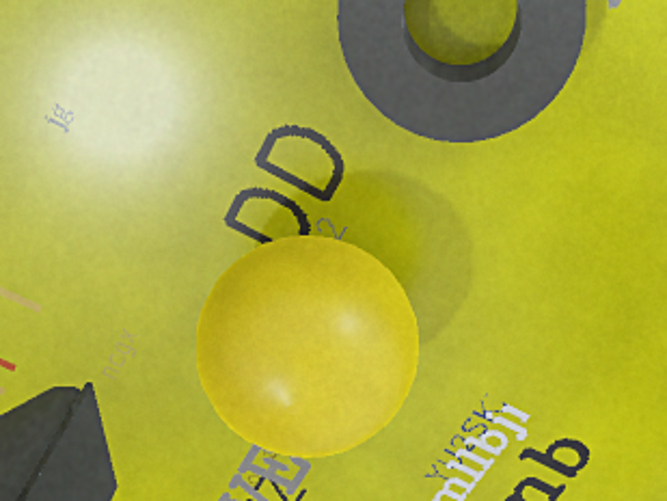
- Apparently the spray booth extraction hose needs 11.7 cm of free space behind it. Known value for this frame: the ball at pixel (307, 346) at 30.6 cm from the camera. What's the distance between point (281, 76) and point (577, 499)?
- 23.6 cm
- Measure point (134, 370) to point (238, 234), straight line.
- 8.4 cm
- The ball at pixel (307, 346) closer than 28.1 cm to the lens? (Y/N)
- N
